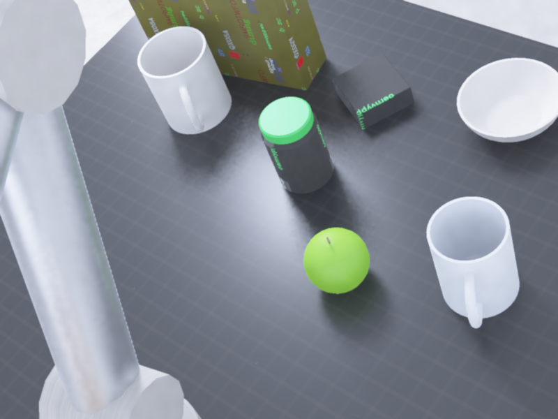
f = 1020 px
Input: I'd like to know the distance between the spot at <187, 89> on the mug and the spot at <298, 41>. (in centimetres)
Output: 15.1 centimetres.
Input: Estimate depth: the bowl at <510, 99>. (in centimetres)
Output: 122.3 centimetres.
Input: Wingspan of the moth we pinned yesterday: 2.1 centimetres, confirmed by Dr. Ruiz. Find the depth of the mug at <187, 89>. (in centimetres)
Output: 128.2 centimetres.
